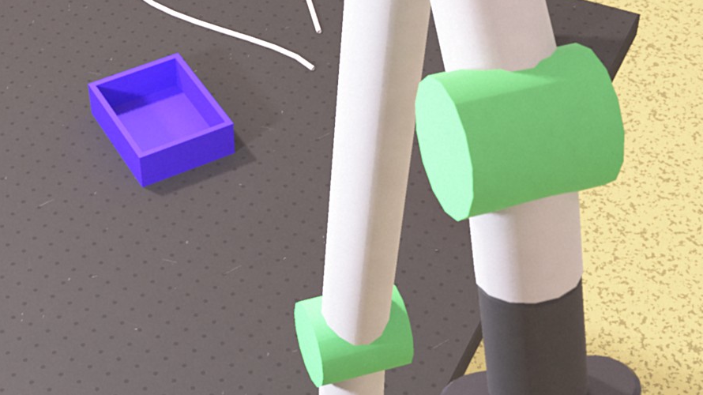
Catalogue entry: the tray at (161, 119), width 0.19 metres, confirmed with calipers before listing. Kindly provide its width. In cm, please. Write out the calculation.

Physical size = 19.0 cm (given)
No estimate is needed, so the answer is 19.0 cm.
